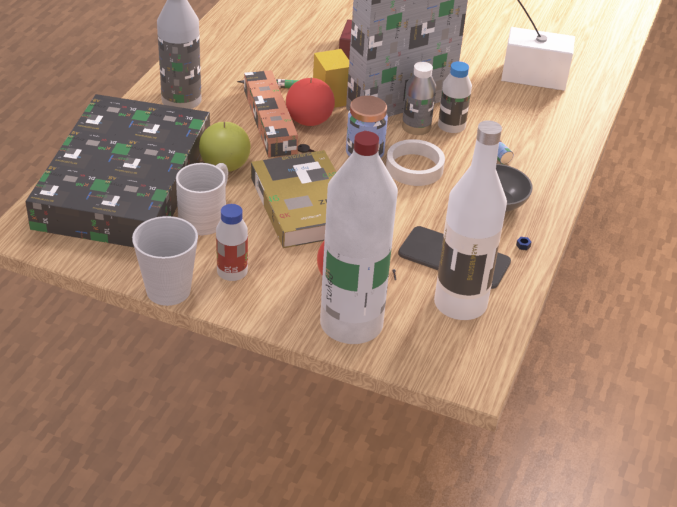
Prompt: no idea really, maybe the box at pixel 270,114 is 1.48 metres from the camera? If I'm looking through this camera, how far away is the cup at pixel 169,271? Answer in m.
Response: Measured from the camera, the cup at pixel 169,271 is 1.55 metres away.

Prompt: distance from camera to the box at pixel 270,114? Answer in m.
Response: Relative to the camera, the box at pixel 270,114 sits at a depth of 1.9 metres.

